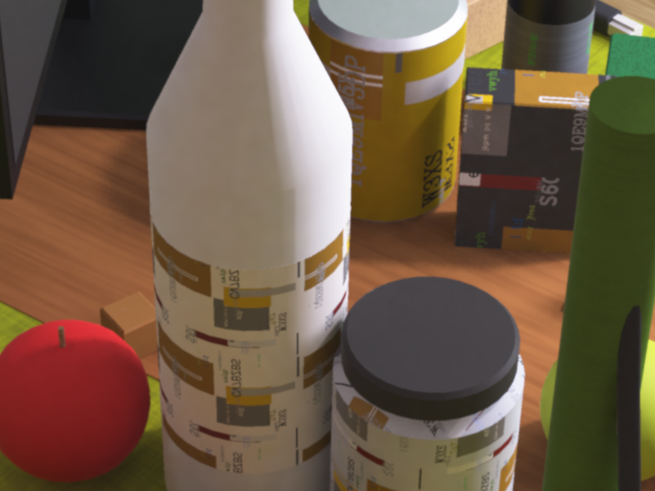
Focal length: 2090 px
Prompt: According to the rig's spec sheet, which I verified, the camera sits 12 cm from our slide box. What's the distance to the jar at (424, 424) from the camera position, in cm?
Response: 78.5 cm

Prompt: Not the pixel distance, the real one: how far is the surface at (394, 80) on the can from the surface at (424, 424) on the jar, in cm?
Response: 22.5 cm

